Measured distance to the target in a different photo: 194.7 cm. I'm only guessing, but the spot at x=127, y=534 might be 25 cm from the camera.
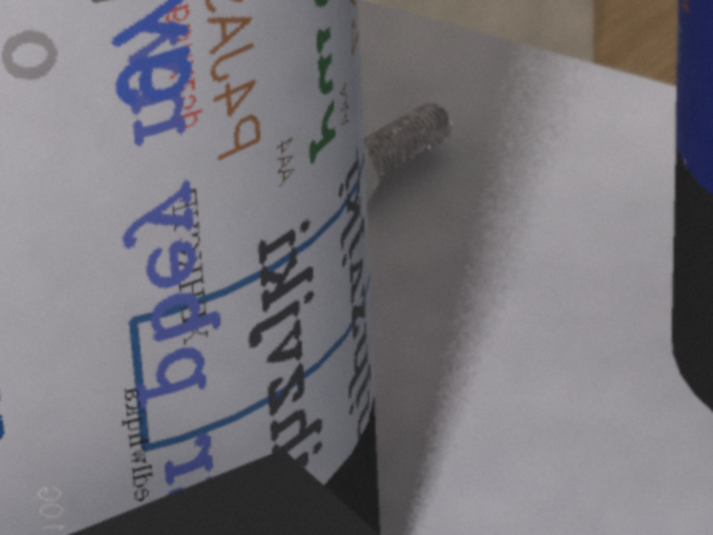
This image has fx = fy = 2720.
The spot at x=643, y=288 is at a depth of 47.7 cm.
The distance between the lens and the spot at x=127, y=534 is 31.8 cm.
